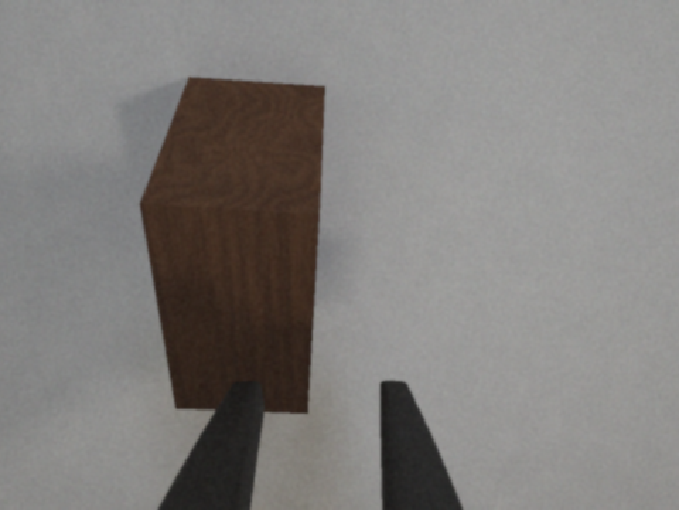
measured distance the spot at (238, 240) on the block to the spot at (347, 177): 6.2 centimetres
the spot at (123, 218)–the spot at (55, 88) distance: 4.4 centimetres
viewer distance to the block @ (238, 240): 13.2 centimetres
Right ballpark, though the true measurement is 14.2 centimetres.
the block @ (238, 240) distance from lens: 14.2 centimetres
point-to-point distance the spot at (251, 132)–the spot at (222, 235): 3.2 centimetres
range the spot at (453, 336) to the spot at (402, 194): 7.3 centimetres
